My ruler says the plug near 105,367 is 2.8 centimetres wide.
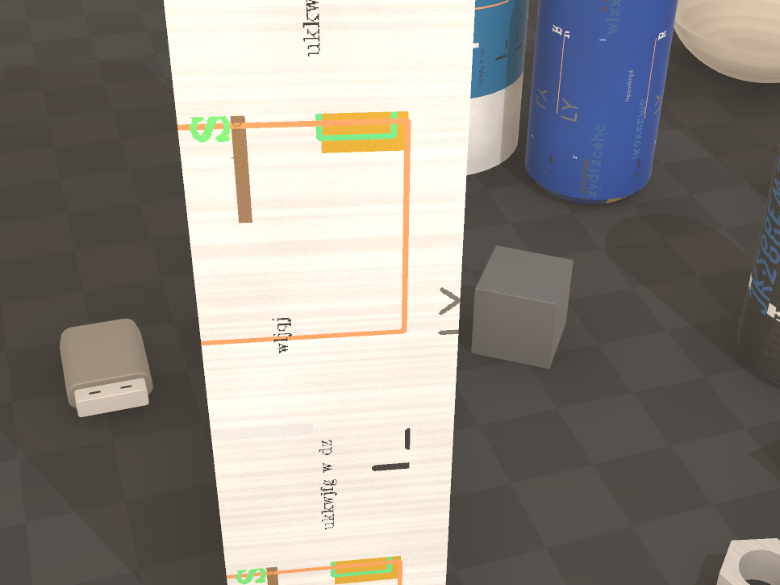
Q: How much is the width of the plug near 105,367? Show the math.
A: Physical span = 2.8 cm, as given
There's nothing to calculate: the width is 2.8 cm.
